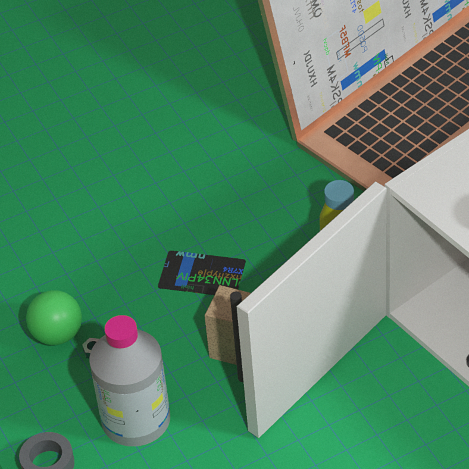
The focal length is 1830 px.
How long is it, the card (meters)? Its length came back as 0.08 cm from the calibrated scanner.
That 0.08 cm doesn't fit this picture. I'd estimate 0.08 m.

